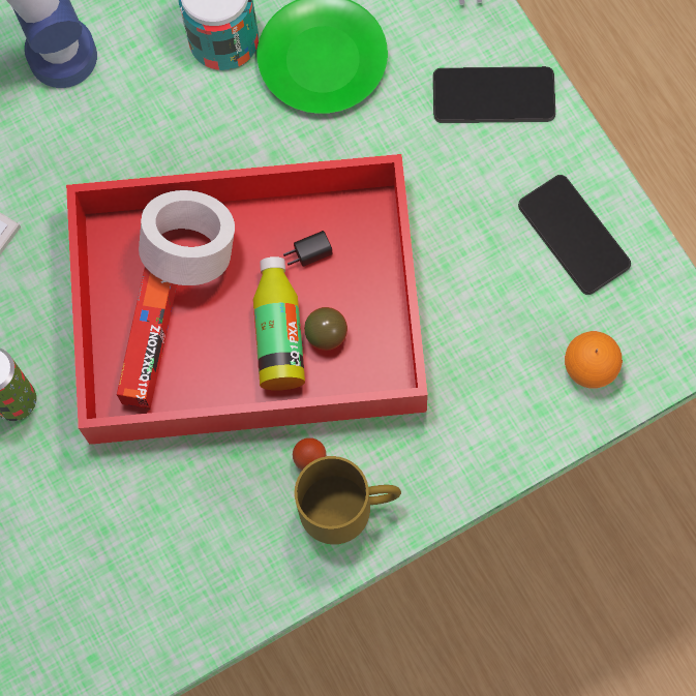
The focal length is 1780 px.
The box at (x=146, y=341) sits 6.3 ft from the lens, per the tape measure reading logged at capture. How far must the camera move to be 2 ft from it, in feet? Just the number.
4.3
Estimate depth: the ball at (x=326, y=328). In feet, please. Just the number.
6.3
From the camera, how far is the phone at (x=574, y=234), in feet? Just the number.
6.5
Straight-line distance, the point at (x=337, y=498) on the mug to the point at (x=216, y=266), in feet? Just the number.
0.9
